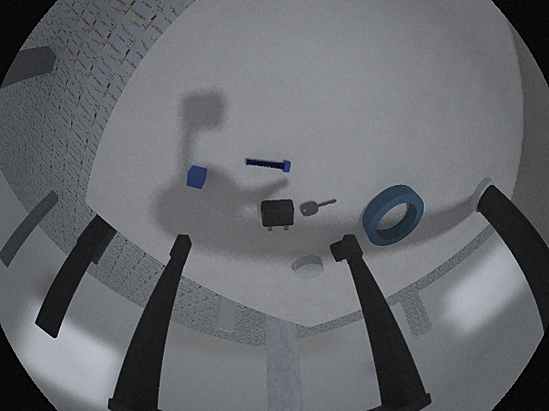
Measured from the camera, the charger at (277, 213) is 22.3 cm away.
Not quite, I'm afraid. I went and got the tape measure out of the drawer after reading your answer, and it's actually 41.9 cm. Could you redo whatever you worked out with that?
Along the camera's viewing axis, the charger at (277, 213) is 41.9 cm out.
